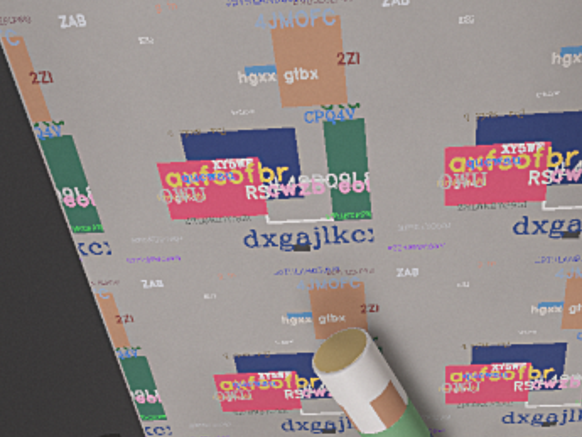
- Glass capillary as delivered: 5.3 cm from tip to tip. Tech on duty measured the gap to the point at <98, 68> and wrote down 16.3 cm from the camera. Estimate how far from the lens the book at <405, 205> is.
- about 17.1 cm
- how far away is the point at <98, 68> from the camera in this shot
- 16.3 cm
